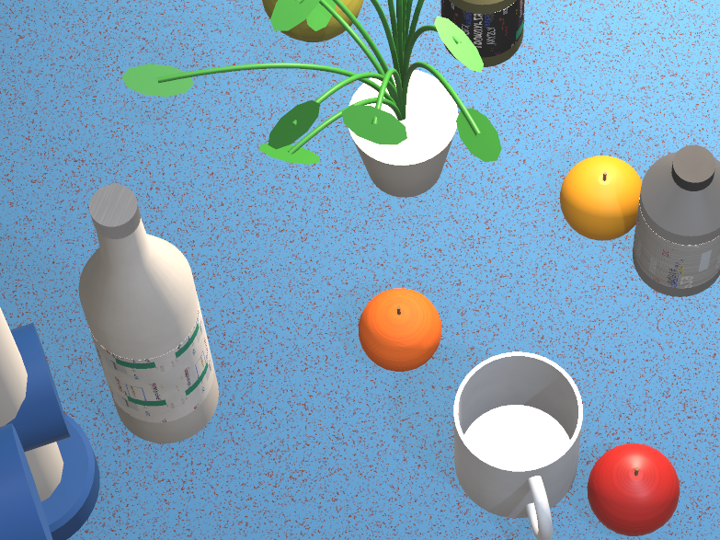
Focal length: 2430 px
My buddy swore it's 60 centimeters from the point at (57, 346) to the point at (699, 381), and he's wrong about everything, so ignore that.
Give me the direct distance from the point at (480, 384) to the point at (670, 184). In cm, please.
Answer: 19
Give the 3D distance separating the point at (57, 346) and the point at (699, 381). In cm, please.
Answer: 47
